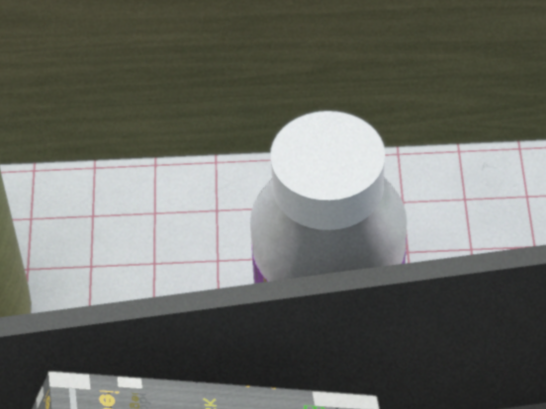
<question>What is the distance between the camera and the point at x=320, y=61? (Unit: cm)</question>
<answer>~107.6 cm</answer>
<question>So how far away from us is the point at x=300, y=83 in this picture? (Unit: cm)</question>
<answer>~109.1 cm</answer>
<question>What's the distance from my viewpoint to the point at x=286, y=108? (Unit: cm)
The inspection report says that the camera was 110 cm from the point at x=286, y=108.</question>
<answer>110 cm</answer>
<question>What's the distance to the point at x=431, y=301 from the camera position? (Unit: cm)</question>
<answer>~47.4 cm</answer>
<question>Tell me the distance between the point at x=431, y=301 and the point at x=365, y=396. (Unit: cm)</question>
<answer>~3.4 cm</answer>
